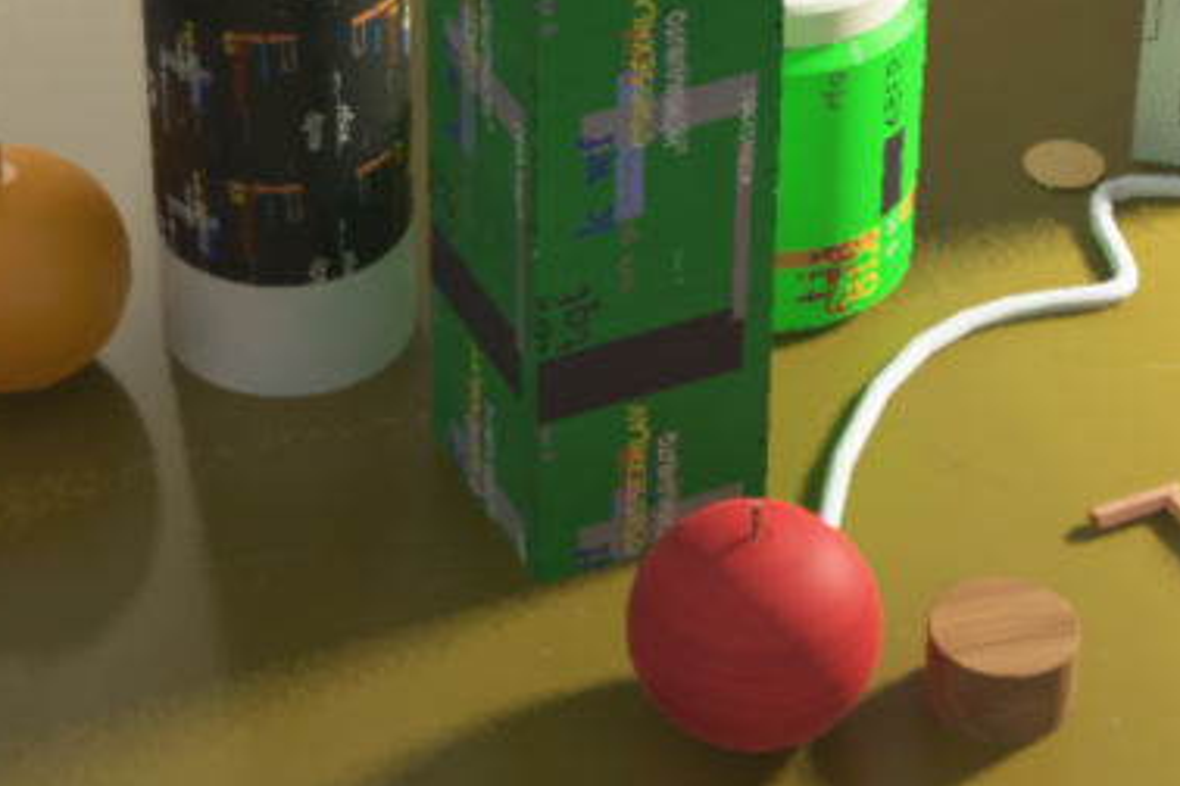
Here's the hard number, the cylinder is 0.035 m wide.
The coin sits 1.238 m from the camera.
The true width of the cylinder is 0.035 m.
